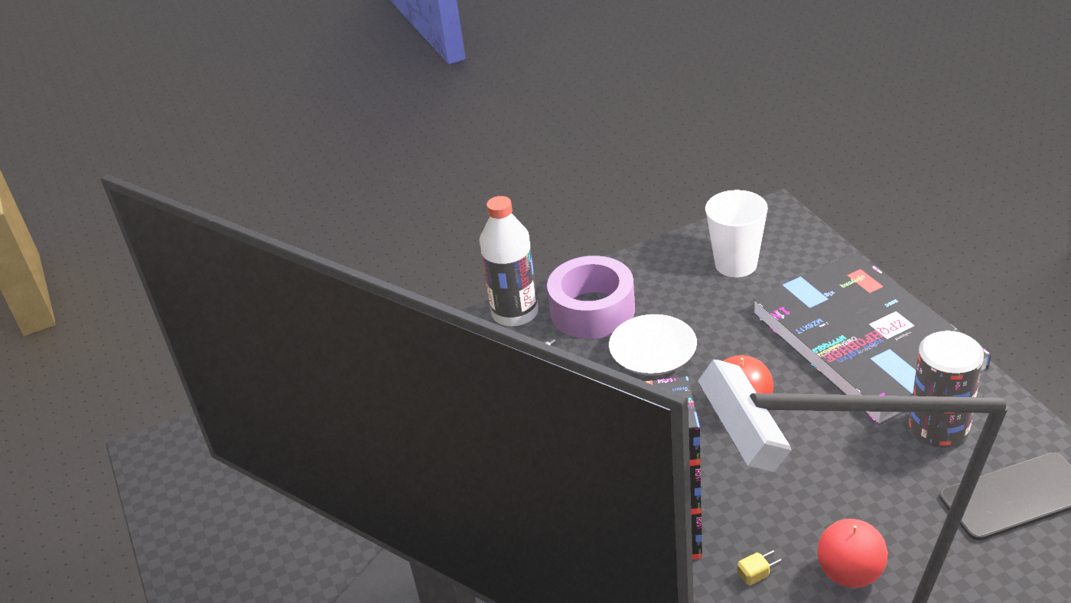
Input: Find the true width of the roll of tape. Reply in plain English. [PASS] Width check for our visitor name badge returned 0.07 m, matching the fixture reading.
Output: Width-wise, the roll of tape comes in at 0.11 m.
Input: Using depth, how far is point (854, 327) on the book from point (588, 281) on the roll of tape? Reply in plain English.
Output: A straight line from point (854, 327) on the book to point (588, 281) on the roll of tape would be 0.35 m long.
